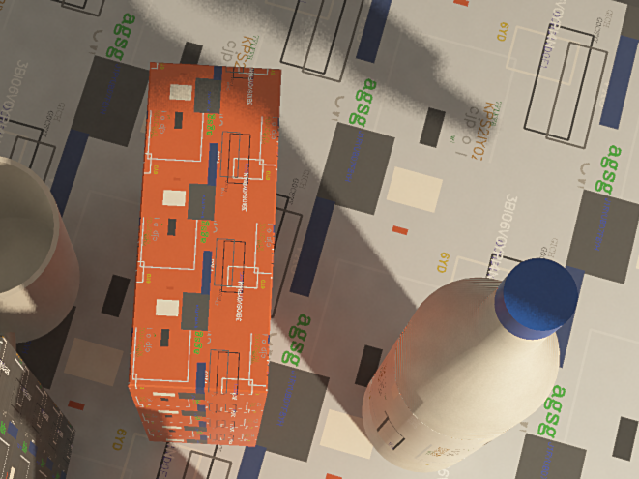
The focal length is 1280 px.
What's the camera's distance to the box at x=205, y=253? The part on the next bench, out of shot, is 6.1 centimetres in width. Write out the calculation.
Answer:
True size ≈ 6.6 cm
Edge pixels: (138, 250), (273, 258)
Apparent size = √((273 - 138)² + (258 - 250)²) = 135 px
Depth = focal length · true size / apparent size = 1280 · 6.6 / 135 = 62.6 cm
